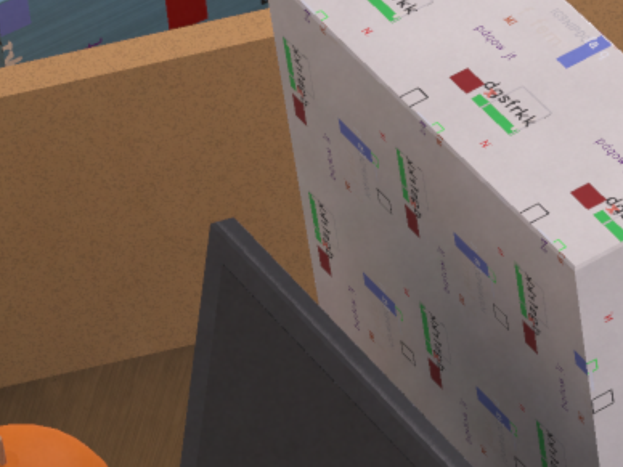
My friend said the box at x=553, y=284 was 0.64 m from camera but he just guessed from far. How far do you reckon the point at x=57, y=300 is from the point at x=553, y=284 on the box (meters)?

About 0.32 m apart.

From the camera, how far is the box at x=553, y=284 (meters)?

1.71 m from the camera.

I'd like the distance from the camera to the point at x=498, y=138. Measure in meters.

Approximately 1.74 m.

